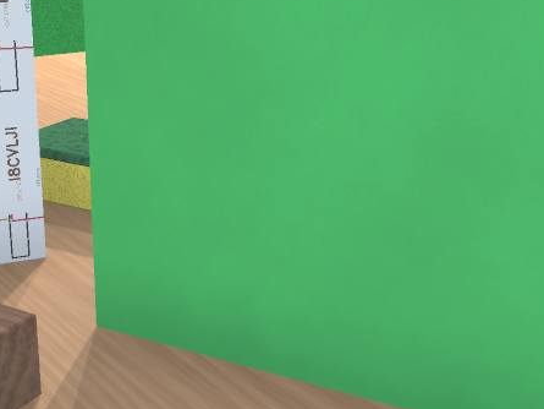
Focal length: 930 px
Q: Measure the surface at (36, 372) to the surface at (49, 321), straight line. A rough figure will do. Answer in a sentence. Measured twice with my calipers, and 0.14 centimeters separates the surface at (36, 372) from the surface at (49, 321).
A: It looks closer to 6 centimeters, so I'd double-check that 0.14 centimeters.
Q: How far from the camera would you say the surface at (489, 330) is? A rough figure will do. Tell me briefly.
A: Close to 31 centimeters.
